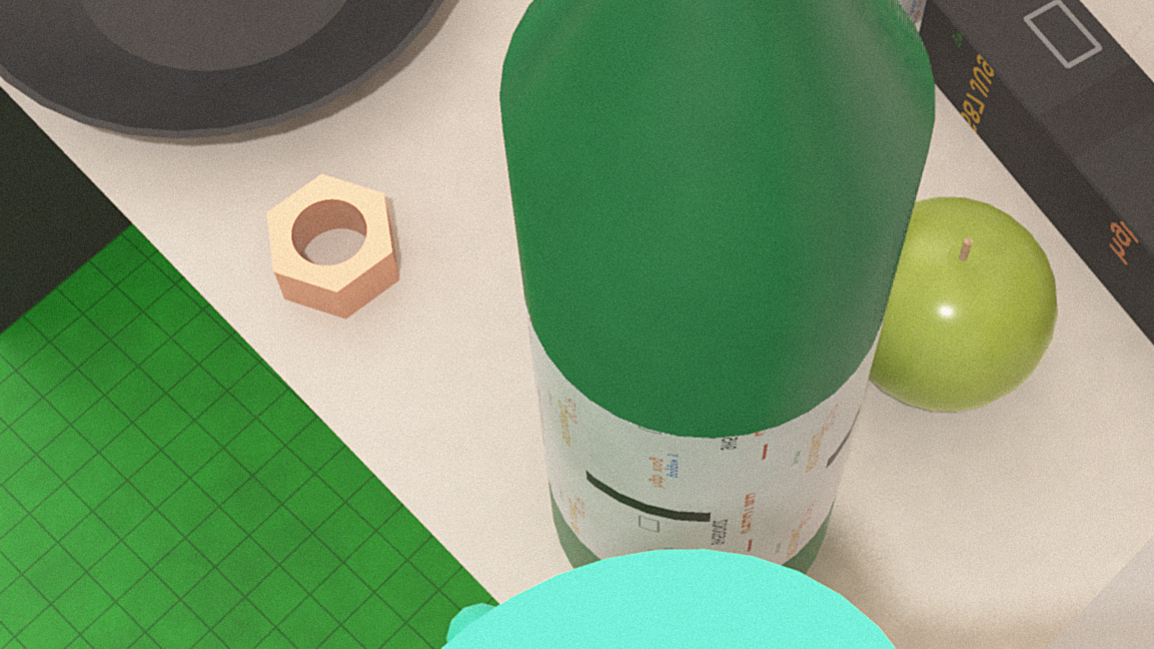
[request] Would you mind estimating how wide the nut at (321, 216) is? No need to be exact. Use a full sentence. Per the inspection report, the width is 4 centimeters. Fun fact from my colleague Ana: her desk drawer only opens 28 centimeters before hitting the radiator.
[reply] The width across the nut at (321, 216) works out to 4 centimeters.
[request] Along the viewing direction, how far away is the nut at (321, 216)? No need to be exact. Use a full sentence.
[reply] The distance from the camera to the nut at (321, 216) is 62 centimeters.
